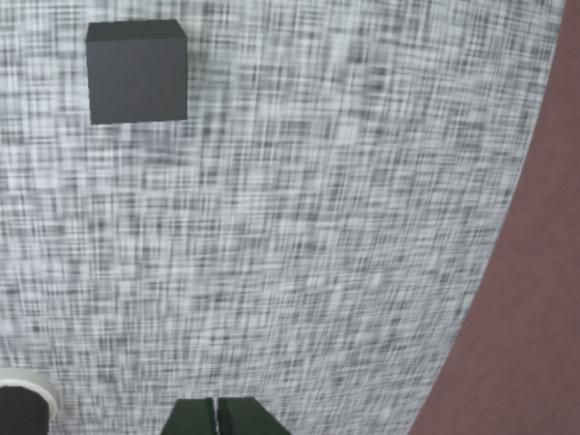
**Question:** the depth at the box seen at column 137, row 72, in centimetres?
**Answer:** 32.9 centimetres.

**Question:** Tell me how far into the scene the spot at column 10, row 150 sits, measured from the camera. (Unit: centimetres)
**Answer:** 38.9 centimetres.

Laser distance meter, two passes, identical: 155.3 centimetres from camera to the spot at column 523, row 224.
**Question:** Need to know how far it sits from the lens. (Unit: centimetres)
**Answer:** 155.3 centimetres.

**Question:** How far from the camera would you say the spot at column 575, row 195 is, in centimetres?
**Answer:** 156.7 centimetres.

